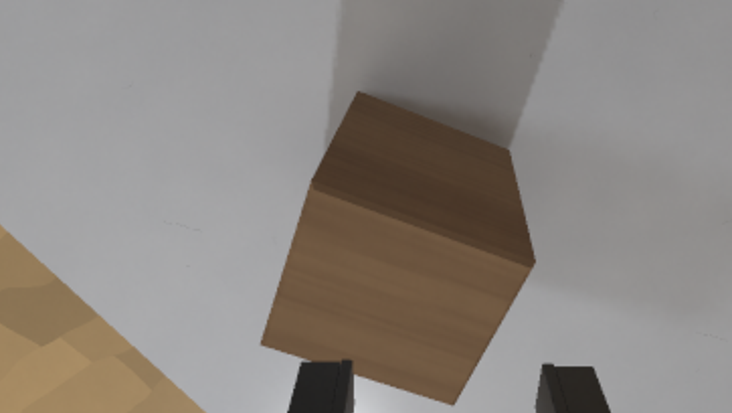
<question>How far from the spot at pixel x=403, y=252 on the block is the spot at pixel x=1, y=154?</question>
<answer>approx. 19.6 centimeters</answer>
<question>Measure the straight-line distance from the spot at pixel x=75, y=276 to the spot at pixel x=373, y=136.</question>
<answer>approx. 17.5 centimeters</answer>
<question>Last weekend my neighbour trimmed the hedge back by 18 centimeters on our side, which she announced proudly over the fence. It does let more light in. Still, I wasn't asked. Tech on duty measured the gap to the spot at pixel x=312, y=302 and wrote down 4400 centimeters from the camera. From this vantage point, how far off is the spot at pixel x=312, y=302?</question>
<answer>About 16.8 centimeters, going by the photo. Is 4400 centimeters a typo?</answer>
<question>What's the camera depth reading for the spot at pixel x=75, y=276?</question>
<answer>approx. 28.8 centimeters</answer>
